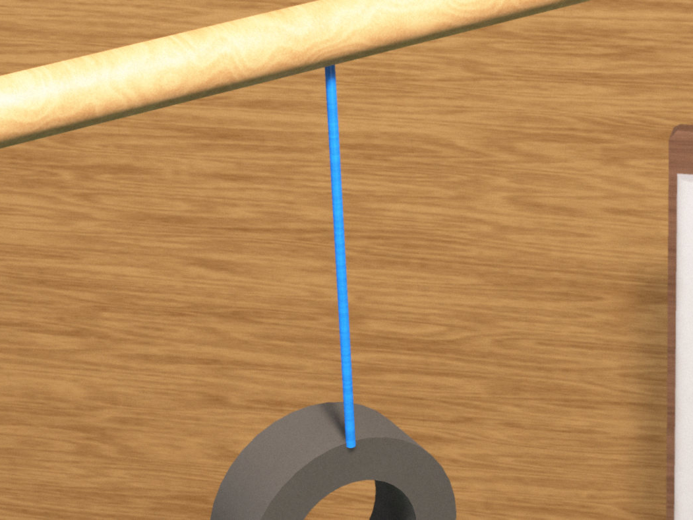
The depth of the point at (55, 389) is 2.758 m.
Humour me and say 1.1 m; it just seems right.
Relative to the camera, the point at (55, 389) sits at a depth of 2.758 m.
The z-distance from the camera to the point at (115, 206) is 2.637 m.
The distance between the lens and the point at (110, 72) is 0.482 m.
